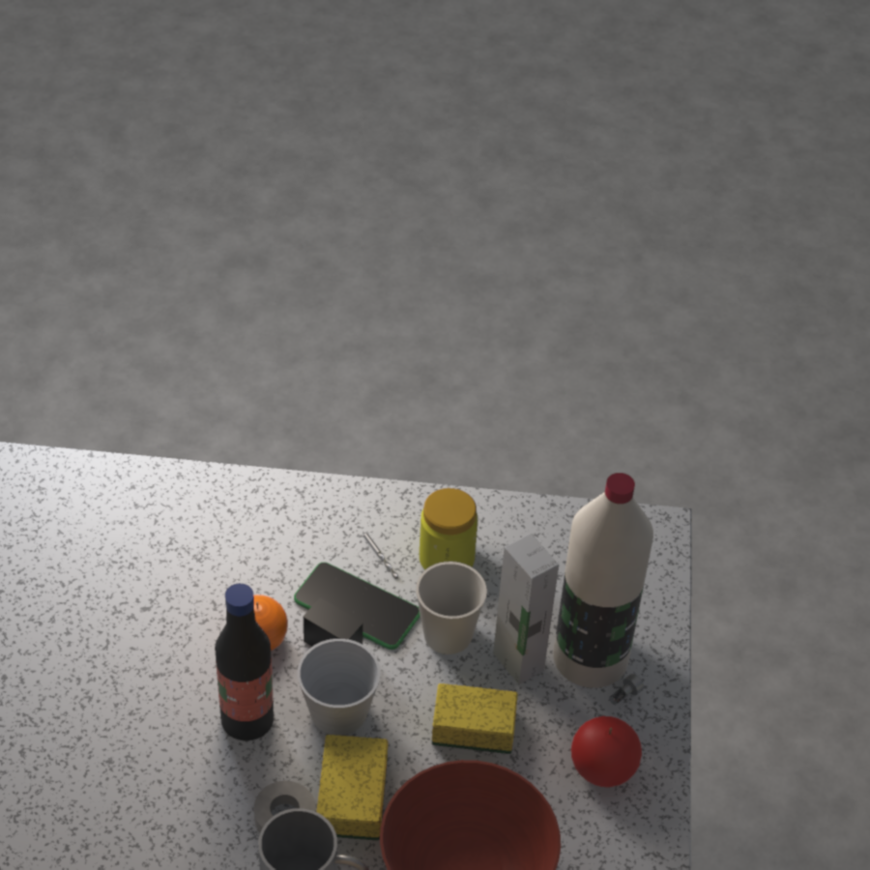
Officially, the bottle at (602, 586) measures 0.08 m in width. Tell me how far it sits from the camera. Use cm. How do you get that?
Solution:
Actual size ≈ 8.0 cm (from the question)
Edges: (565, 574), (642, 585)
Apparent size = √((642 - 565)² + (585 - 574)²) = 78 px
Focal length ≈ 1890 px
Distance from the camera = focal length × actual size / apparent size = 1890 × 8.0 / 78 = 193.8 cm
